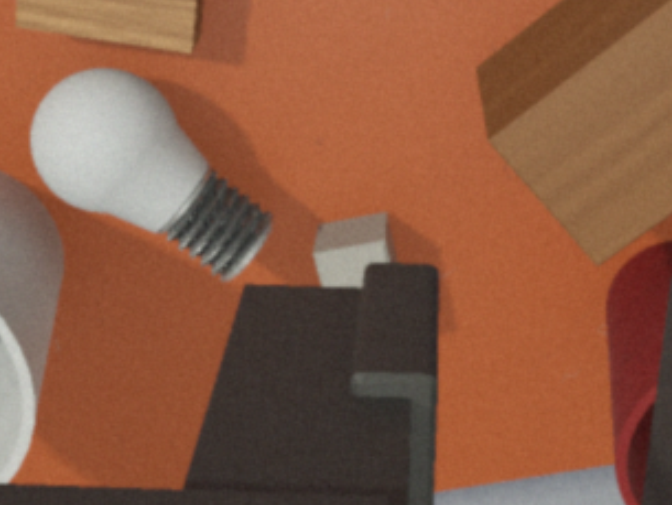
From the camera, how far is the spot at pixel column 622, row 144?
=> 30 centimetres
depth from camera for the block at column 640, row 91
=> 29.3 centimetres
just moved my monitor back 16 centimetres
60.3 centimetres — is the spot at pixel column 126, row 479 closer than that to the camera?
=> Yep
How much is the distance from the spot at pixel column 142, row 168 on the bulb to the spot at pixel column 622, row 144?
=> 13.2 centimetres
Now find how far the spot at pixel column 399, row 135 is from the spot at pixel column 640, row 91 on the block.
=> 9.4 centimetres
